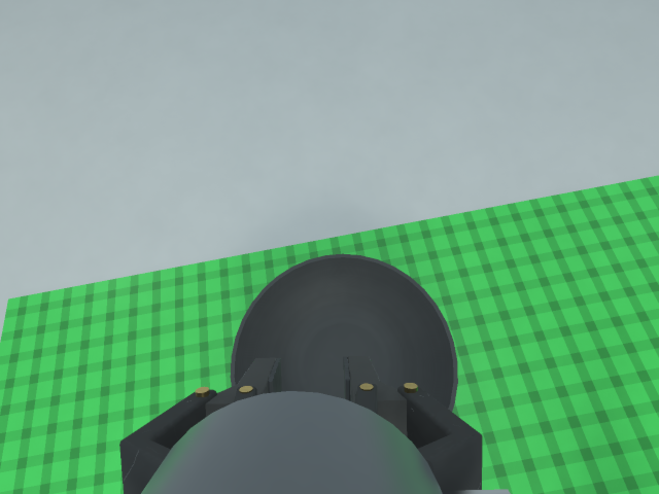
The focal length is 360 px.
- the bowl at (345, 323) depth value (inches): 12.1
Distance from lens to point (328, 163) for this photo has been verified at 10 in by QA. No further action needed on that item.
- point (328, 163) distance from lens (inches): 10
